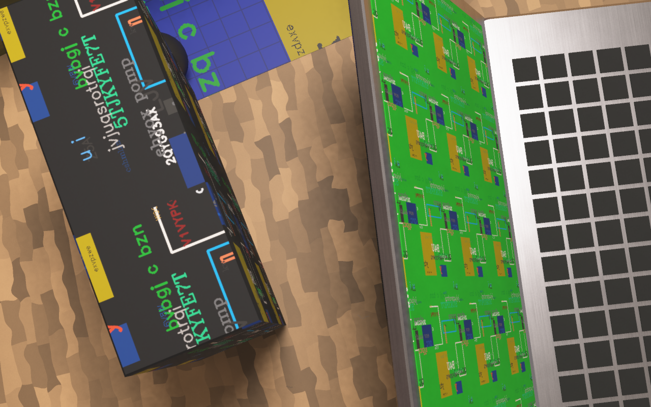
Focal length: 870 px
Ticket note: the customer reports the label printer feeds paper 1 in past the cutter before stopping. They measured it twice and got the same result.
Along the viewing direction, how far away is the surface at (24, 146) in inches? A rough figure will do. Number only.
23

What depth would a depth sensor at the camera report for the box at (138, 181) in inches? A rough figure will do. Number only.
14

